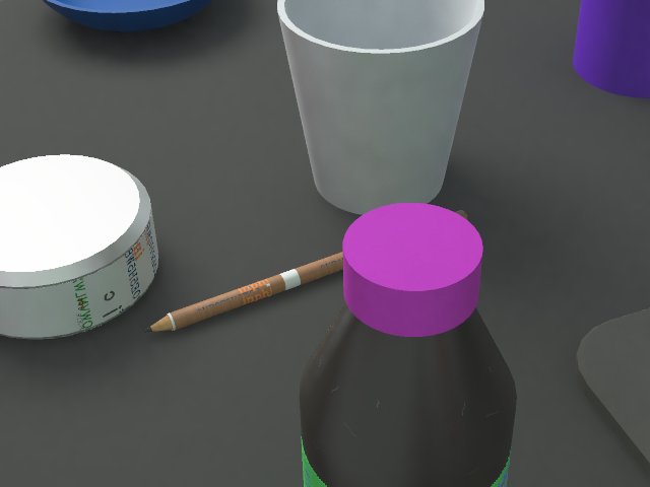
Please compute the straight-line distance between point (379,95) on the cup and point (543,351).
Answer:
roughly 11.9 cm
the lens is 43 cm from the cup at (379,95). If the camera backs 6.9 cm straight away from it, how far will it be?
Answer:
That comes to 49.9 cm.
